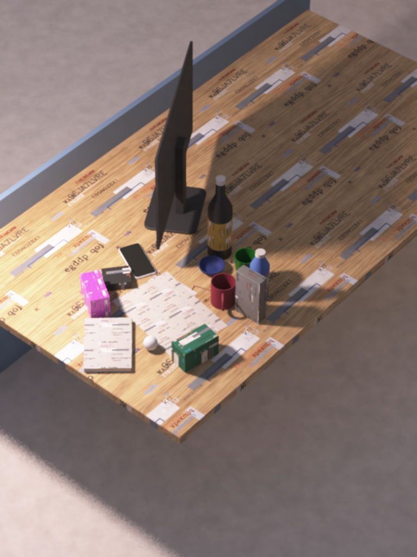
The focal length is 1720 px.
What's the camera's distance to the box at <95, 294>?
Roughly 5.11m
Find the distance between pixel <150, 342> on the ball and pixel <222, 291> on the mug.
Roughly 0.28m
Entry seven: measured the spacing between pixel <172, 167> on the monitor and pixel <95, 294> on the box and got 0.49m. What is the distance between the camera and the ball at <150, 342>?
Roughly 5.08m
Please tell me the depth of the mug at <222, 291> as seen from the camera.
Roughly 5.18m
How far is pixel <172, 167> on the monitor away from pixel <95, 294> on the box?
0.49m
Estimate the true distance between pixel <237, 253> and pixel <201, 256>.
Roughly 0.18m
